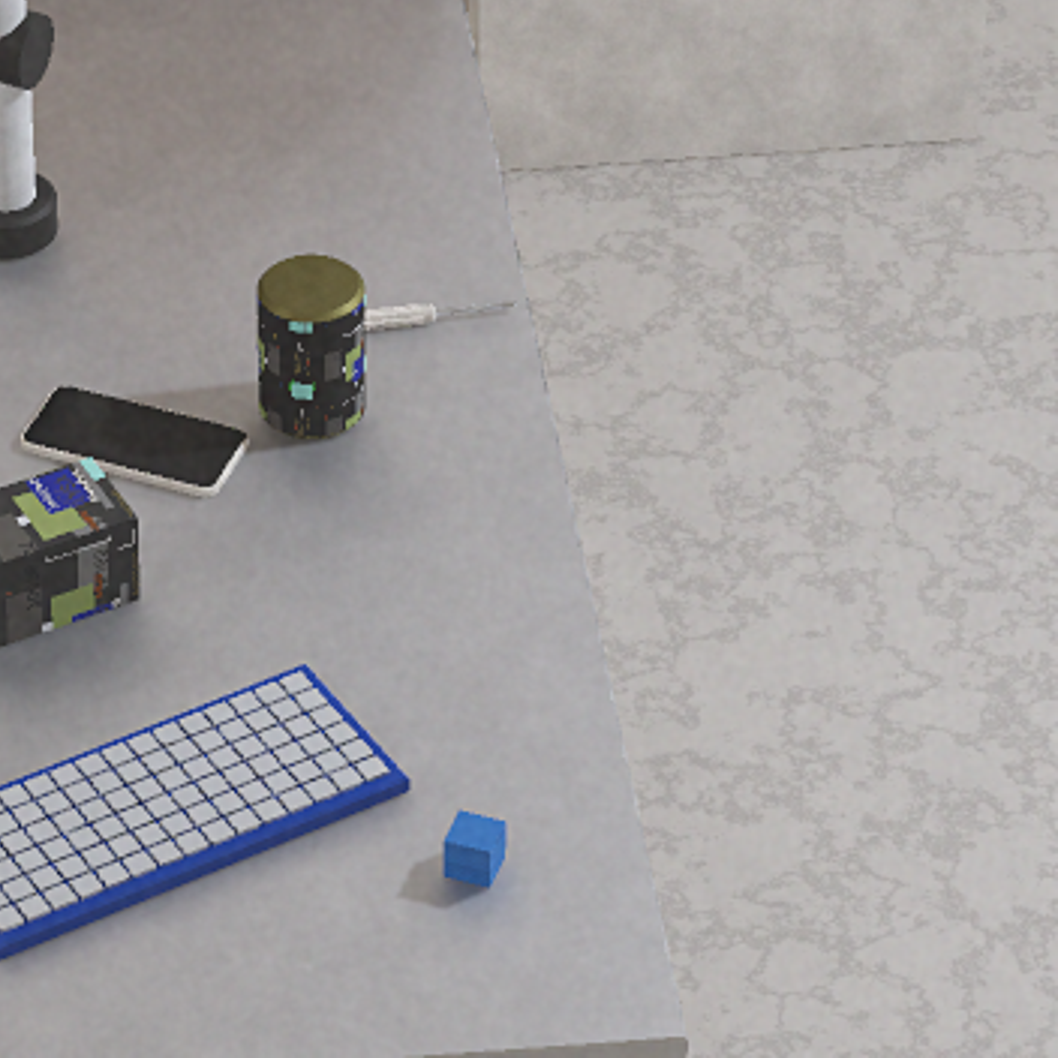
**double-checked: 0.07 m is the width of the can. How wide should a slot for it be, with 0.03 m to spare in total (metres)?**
0.1 m

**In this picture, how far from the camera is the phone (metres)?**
3.85 m

